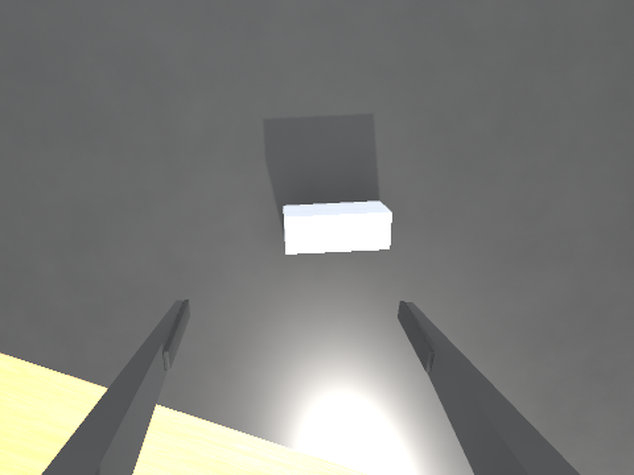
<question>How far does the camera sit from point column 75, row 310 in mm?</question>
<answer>329 millimetres</answer>
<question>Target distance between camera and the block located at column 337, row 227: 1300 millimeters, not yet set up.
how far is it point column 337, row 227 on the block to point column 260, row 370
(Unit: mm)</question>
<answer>176 millimetres</answer>
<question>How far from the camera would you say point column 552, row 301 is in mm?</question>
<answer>382 millimetres</answer>
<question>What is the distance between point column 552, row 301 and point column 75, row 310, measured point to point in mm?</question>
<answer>447 millimetres</answer>
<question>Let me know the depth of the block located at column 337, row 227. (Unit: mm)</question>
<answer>294 millimetres</answer>
